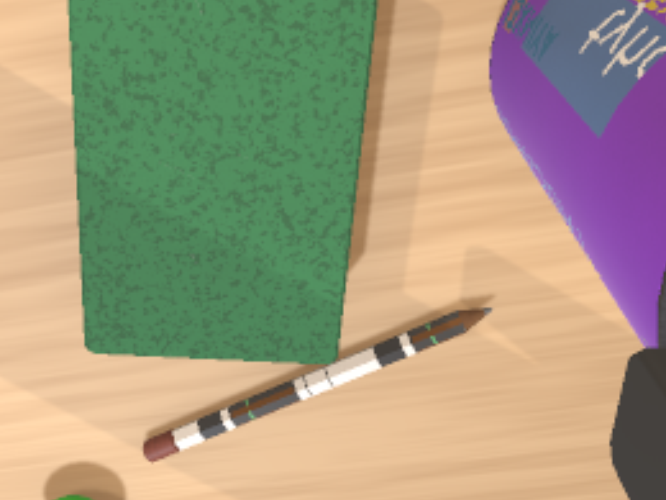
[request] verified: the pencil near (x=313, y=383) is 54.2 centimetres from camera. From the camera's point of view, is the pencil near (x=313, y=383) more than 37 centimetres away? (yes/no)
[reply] Yes.
